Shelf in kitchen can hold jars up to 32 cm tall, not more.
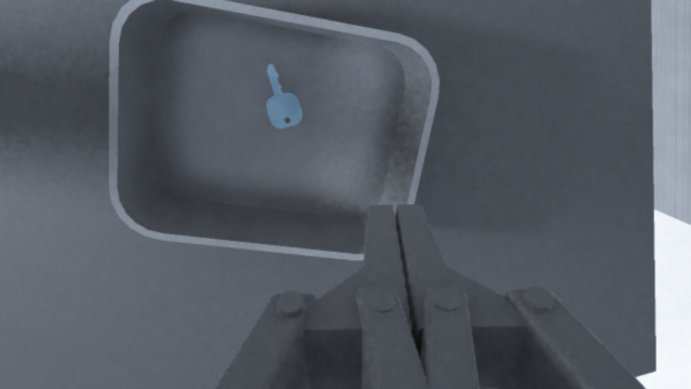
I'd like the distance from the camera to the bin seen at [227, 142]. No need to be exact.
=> 29 cm
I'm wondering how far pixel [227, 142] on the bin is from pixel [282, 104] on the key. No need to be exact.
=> 5 cm
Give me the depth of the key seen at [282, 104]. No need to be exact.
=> 28 cm
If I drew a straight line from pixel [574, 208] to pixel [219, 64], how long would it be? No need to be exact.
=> 29 cm
